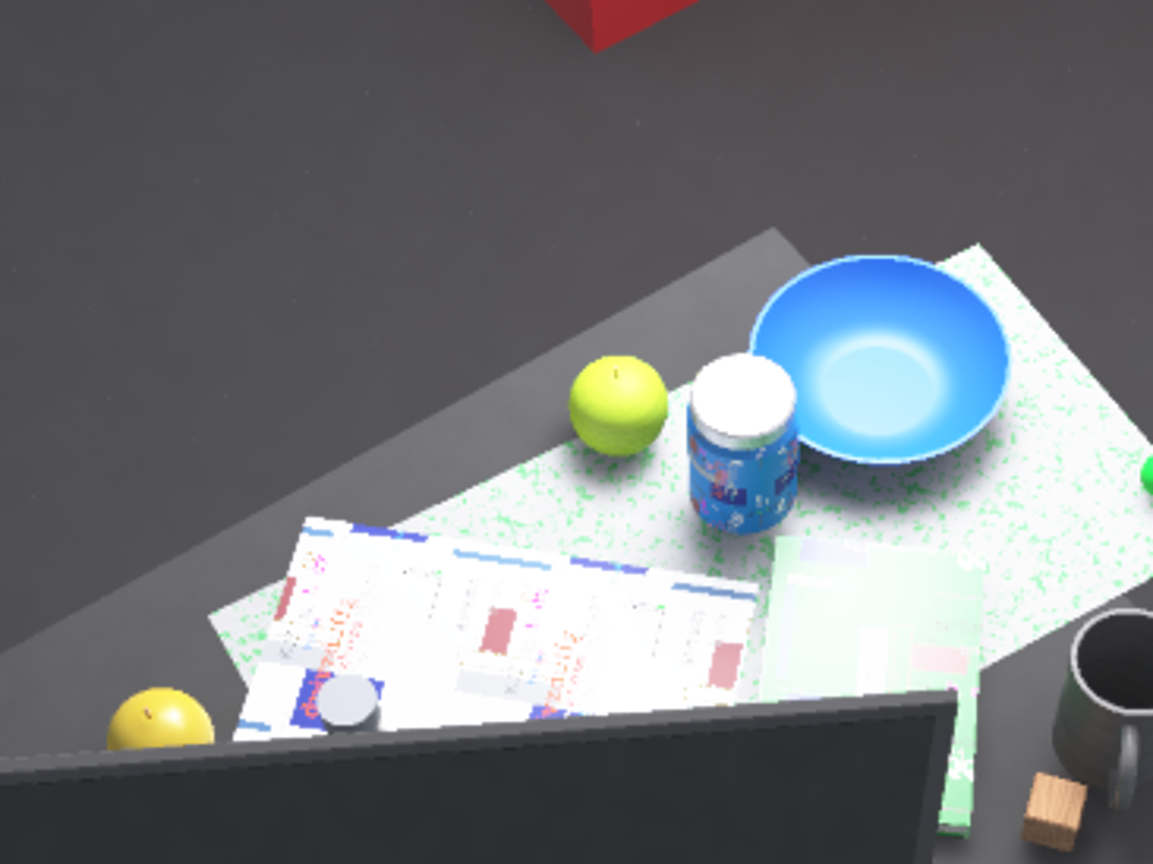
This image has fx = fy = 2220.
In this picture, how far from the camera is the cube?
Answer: approximately 1.29 metres
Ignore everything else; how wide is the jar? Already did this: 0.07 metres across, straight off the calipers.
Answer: 0.07 metres
